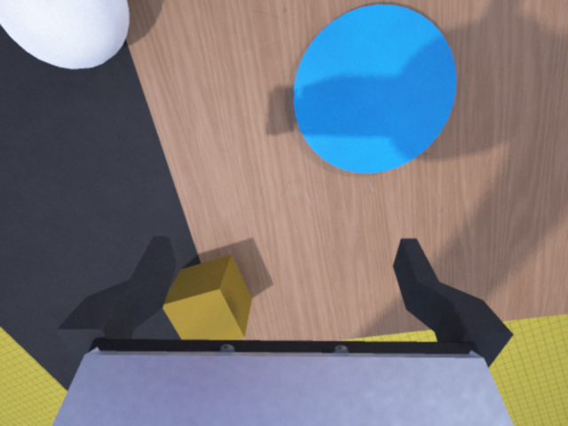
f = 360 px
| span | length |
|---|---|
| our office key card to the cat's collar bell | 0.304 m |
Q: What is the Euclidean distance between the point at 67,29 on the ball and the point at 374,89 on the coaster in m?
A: ~0.158 m
